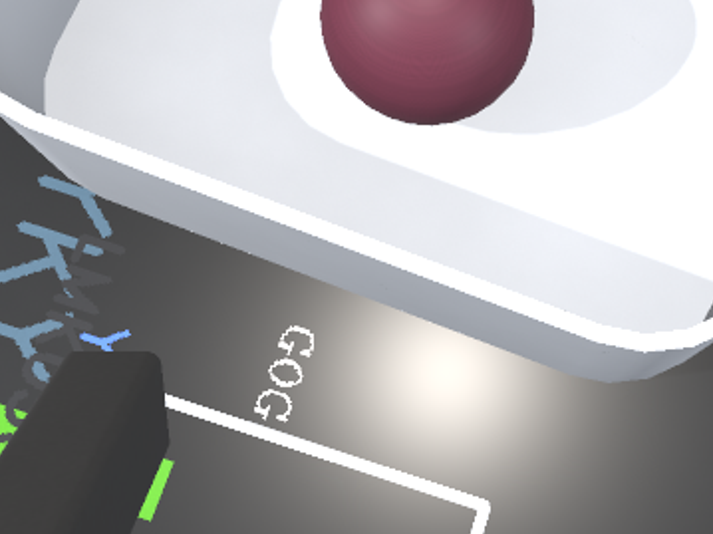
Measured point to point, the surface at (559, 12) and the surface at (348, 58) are 84 mm apart.
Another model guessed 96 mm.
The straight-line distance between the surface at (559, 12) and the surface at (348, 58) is 84 mm.
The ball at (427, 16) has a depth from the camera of 301 mm.
